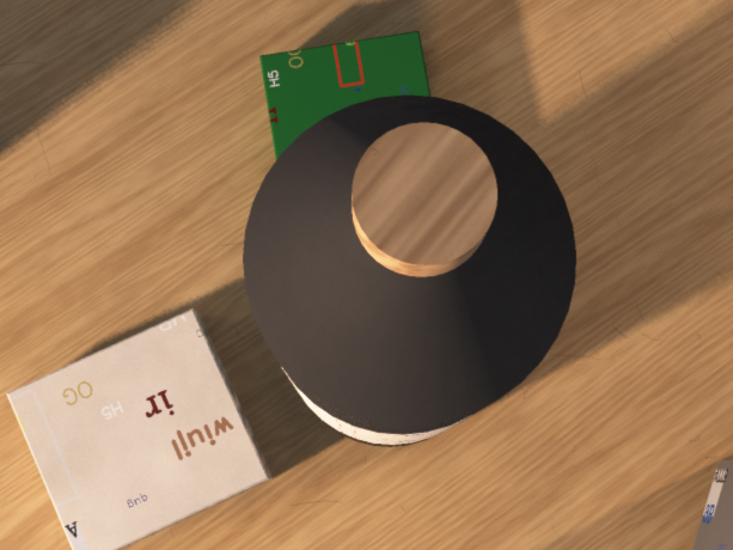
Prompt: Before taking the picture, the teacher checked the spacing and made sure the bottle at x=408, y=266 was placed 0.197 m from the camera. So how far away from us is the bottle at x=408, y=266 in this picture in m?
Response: 0.197 m

